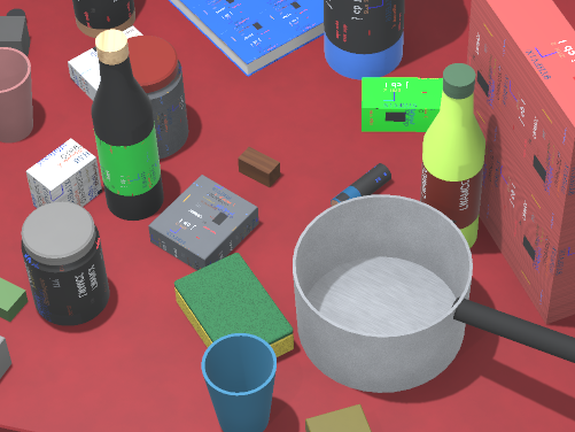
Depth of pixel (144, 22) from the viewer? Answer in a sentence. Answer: The camera is 1.96 m from pixel (144, 22).
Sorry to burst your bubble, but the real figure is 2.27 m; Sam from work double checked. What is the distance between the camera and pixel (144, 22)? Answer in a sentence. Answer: It's 2.27 m, as stated.
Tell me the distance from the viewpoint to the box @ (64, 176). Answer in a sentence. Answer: It's 2.02 m away.
